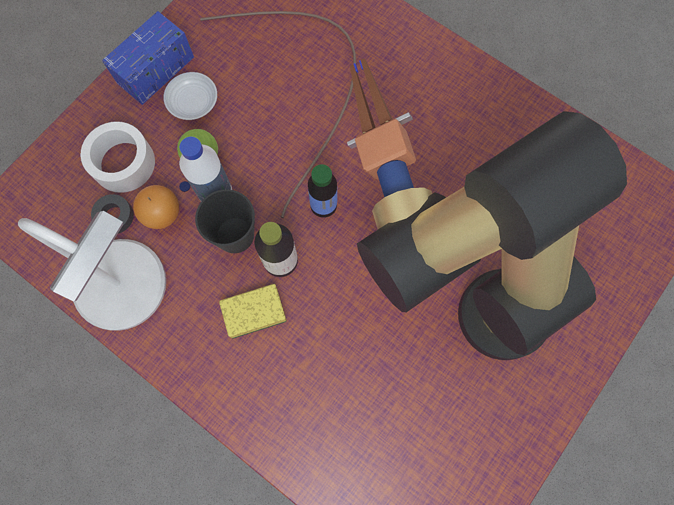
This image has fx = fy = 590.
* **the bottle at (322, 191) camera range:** 87.2 cm
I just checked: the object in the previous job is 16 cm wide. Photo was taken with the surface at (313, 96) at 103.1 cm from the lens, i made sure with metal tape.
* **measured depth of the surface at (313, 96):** 103.1 cm
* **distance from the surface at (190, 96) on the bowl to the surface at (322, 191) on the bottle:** 33.5 cm
